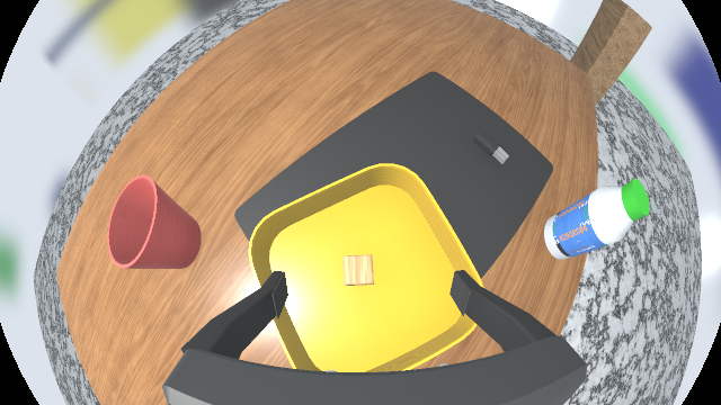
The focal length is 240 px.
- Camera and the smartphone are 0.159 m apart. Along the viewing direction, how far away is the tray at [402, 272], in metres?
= 0.188
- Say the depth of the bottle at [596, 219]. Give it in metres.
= 0.12
